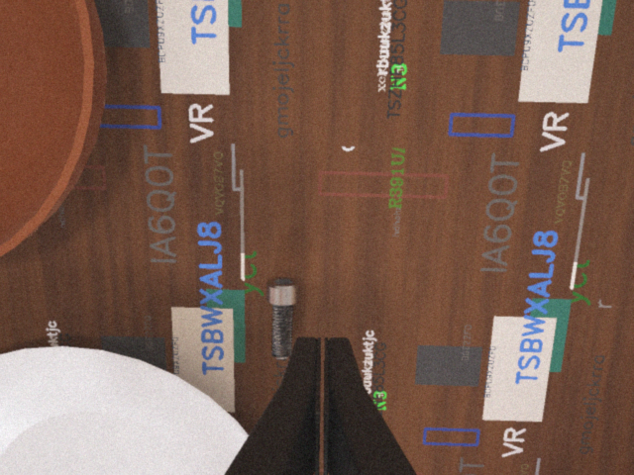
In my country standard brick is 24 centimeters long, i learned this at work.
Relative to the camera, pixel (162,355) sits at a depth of 24.2 centimeters.
